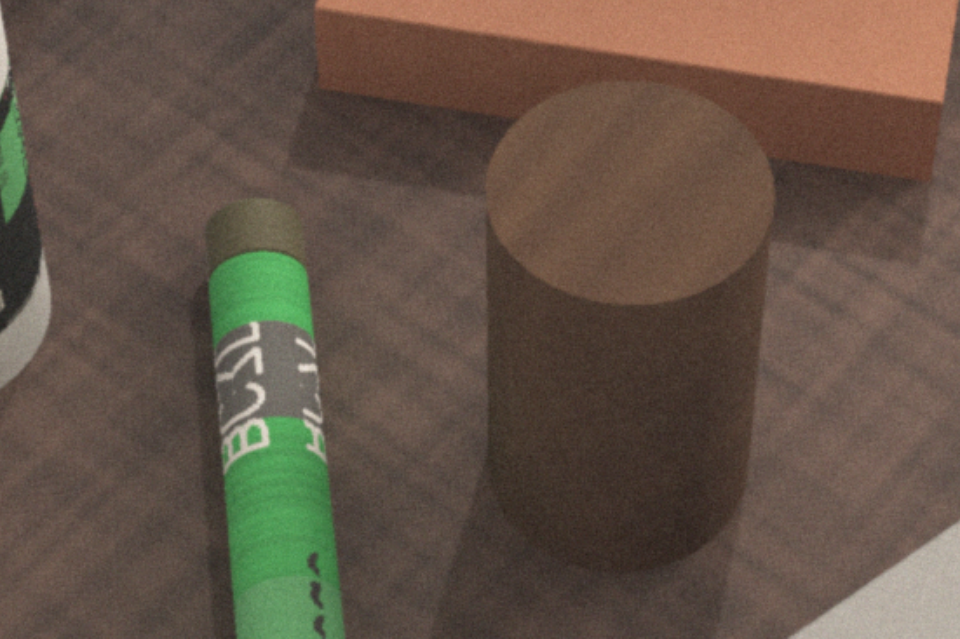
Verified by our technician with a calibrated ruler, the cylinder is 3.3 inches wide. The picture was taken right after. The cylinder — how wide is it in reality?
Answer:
3.3 inches
